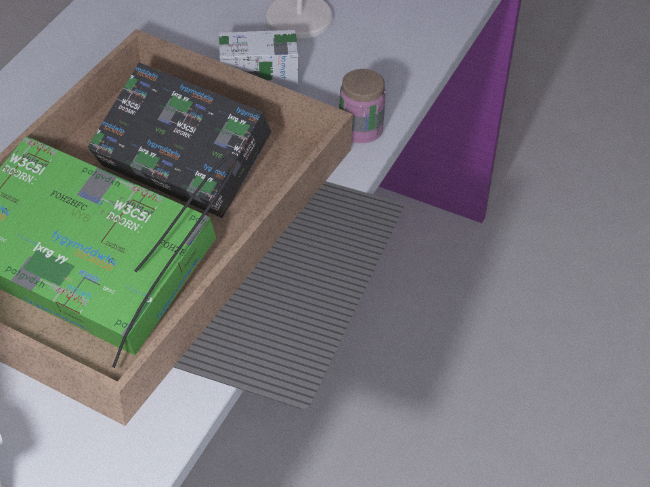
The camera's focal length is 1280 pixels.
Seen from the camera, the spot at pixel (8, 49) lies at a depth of 322 centimeters.
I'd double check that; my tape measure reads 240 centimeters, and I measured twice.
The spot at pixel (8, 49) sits 240 centimeters from the camera.
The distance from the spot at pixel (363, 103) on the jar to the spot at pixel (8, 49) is 116 centimeters.
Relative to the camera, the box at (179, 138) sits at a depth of 140 centimeters.
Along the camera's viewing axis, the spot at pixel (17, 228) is 132 centimeters out.
